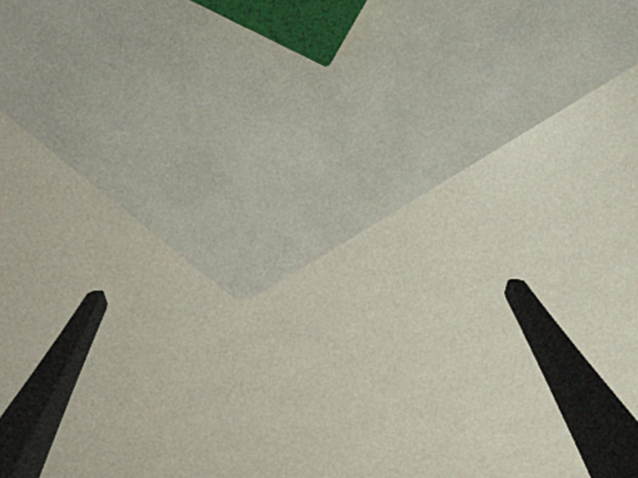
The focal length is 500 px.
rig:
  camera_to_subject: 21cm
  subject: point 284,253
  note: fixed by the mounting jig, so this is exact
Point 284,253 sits 21cm from the camera.
